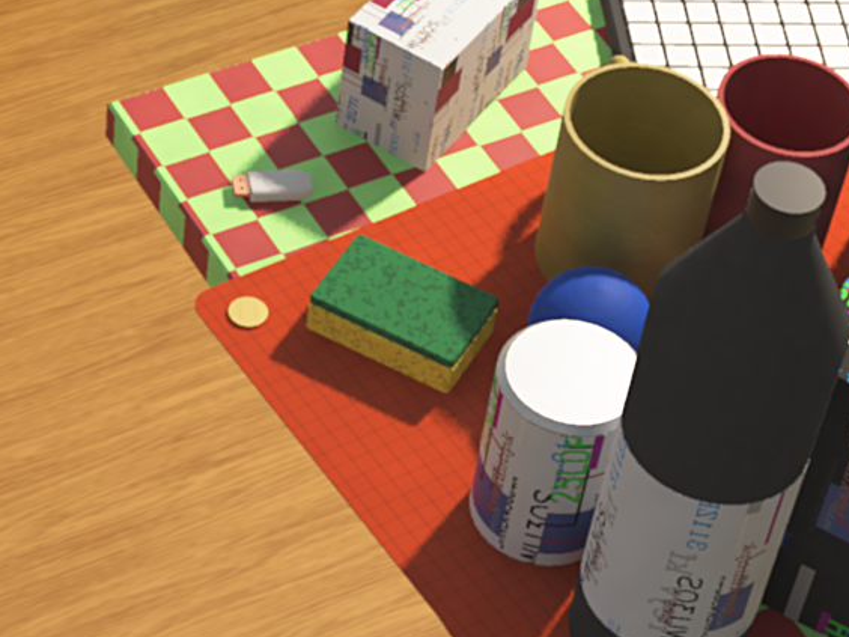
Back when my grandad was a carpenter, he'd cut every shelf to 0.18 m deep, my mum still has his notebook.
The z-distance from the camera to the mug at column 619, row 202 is 1.49 m.
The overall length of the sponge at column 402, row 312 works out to 0.09 m.
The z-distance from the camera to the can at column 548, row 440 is 1.36 m.
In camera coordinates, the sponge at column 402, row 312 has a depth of 1.5 m.
